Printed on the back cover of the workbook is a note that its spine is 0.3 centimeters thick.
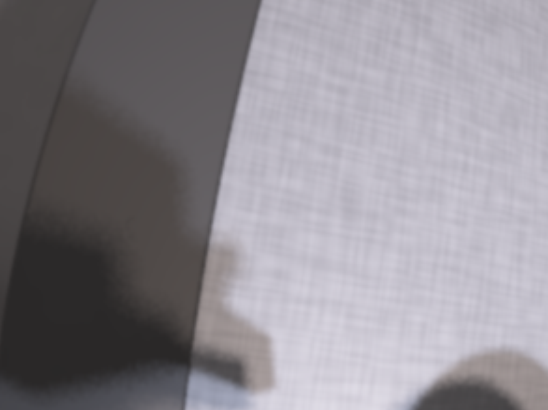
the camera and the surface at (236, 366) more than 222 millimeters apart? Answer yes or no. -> No.
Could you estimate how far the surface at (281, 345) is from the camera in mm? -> 195 millimeters.
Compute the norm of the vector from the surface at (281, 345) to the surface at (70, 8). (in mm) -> 1094 millimeters.
